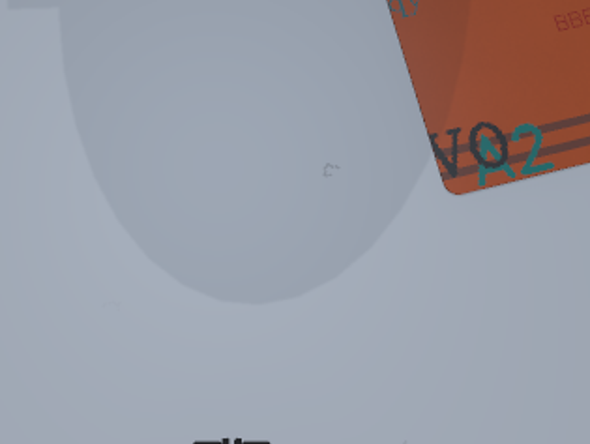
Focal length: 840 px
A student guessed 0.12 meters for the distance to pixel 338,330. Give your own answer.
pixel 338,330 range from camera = 0.17 meters
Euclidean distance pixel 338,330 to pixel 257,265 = 0.02 meters
